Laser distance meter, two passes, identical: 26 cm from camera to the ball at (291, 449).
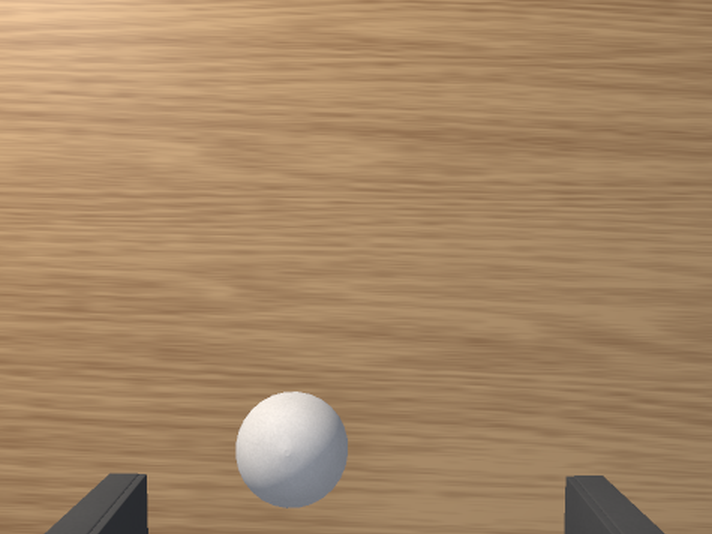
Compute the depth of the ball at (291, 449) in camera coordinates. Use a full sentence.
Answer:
Relative to the camera, the ball at (291, 449) sits at a depth of 26 cm.
